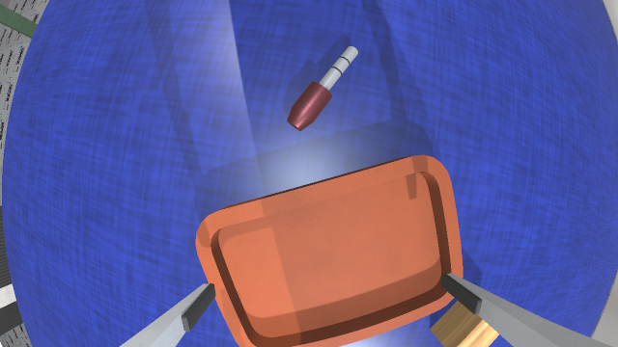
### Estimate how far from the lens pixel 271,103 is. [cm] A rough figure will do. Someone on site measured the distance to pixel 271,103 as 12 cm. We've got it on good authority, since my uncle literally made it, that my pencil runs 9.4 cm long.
12 cm

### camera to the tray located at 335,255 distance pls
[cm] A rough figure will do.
~12 cm

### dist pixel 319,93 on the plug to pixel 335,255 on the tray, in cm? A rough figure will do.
~8 cm

